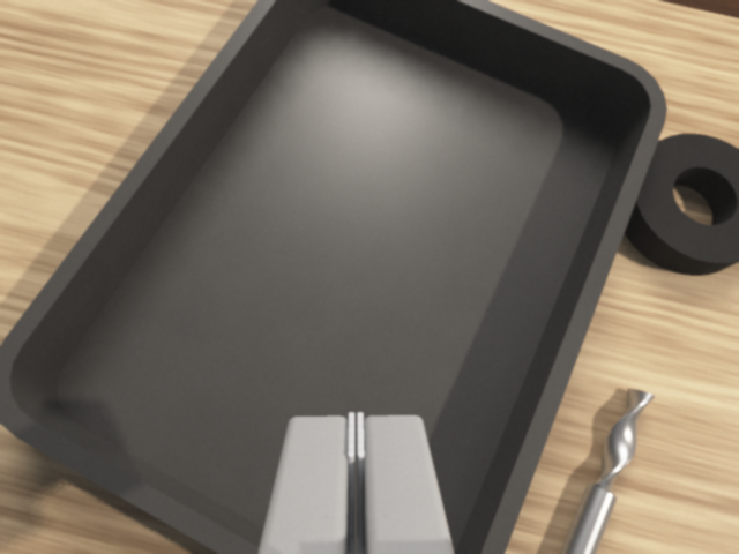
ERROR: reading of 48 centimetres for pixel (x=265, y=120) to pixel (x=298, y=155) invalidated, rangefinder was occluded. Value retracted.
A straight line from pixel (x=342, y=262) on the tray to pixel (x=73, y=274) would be 11.6 centimetres long.
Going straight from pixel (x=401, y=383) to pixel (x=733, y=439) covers 15.6 centimetres.
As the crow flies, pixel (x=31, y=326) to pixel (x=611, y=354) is 25.4 centimetres.
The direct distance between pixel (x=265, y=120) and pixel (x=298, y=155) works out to 2.8 centimetres.
